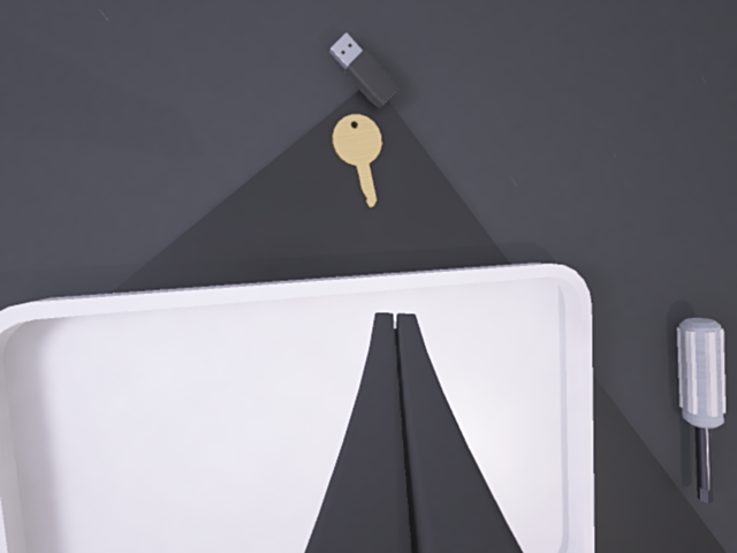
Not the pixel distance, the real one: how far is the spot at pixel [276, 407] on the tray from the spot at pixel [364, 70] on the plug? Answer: around 17.9 centimetres
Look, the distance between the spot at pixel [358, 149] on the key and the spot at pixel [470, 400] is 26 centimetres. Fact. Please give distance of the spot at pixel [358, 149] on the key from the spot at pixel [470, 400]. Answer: 26 centimetres
